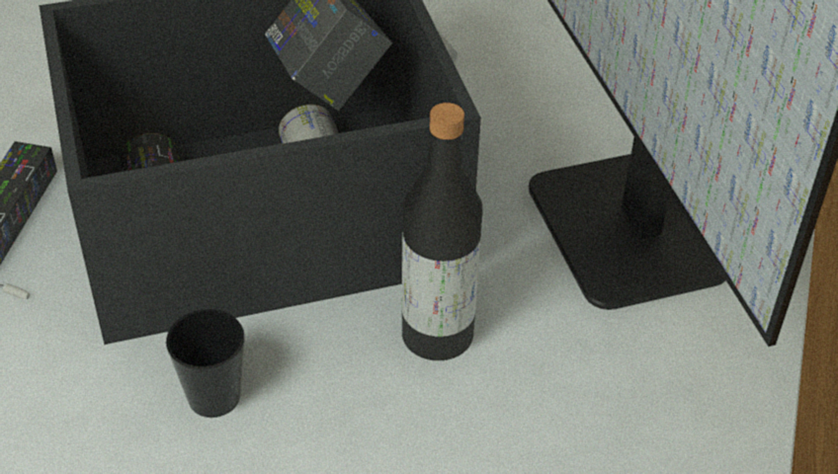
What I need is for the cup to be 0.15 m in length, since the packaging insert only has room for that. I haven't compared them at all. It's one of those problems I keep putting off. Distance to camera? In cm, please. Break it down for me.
Real size ≈ 10.7 cm
Opposite edges: (205, 309), (205, 417)
Size in pixels = 417 - 309 = 108 px
Focal length ≈ 1320 px
Depth = focal length · real size / size in pixels = 1320 · 10.7 / 108 = 130.8 cm
